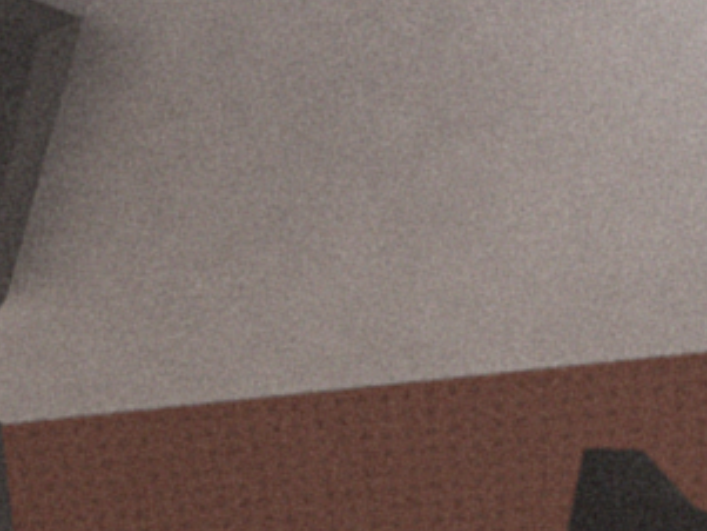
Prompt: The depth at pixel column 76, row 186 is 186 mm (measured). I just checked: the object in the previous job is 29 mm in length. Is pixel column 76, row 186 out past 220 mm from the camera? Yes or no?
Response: no

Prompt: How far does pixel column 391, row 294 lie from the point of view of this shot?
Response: 202 mm

